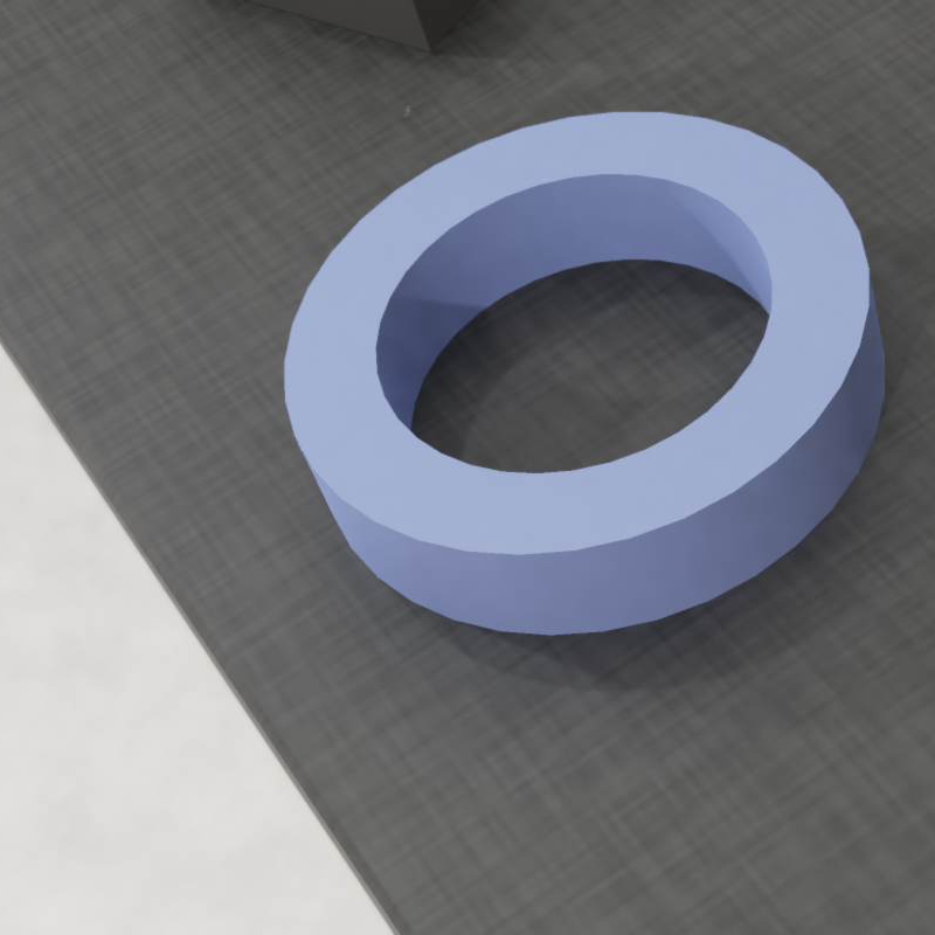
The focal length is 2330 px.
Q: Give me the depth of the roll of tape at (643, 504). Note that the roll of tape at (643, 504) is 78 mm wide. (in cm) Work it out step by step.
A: True size: about 7.8 cm, as given
Edges: (298, 441), (874, 307)
Size in the image = sqrt((874 - 298)^2 + (441 - 307)^2) = 591 px
Distance = focal length * true size / size in the image = 2330 * 7.8 / 591 = 30.8 cm
